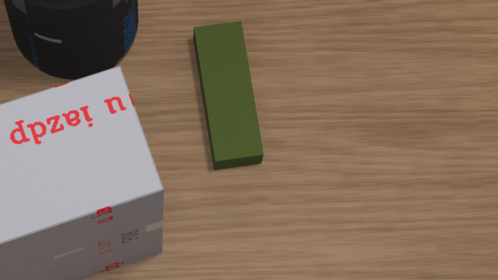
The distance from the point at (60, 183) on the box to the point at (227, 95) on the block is 187 mm.
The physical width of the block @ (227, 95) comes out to 31 mm.
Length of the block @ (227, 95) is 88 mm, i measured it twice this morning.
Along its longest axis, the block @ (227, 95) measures 88 mm.
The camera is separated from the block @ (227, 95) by 878 mm.
